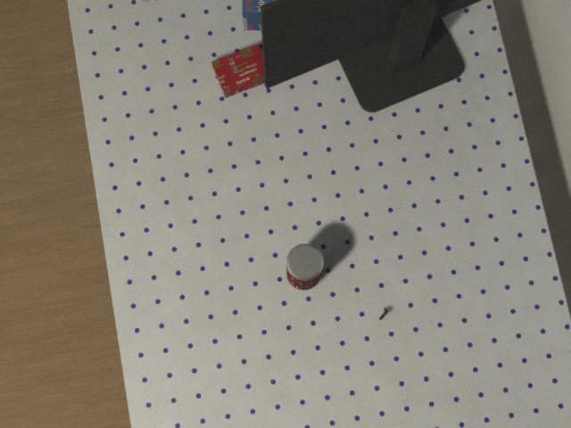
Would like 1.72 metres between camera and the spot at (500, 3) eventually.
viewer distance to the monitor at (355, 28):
1.78 metres
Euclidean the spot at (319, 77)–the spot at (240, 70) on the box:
0.16 metres
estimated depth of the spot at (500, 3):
2.35 metres
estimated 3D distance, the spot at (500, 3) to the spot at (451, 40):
0.37 metres
